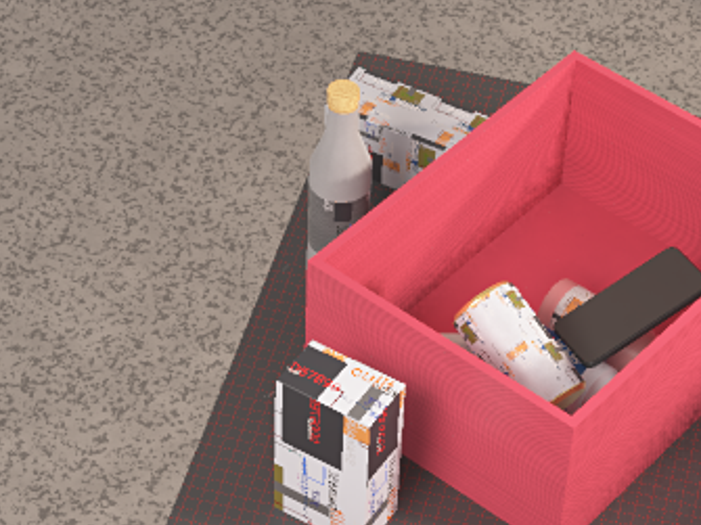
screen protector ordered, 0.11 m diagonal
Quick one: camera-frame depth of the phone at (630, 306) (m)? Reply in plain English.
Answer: It's roughly 2.44 m from the lens.
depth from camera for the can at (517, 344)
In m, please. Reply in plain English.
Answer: Around 2.35 m.
